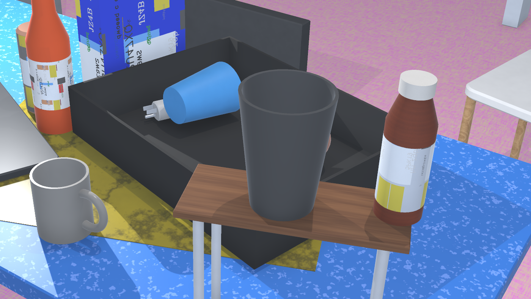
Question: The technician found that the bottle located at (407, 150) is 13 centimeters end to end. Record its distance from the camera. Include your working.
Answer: True span = 13.0 cm (as stated)
Edge pixels: (393, 225), (420, 70)
Apparent span = √((420 - 393)² + (225 - 70)²) = 157 px
Focal length ≈ 760 px
Distance = focal length · true span / apparent span = 760 · 13.0 / 157 = 62.9 cm
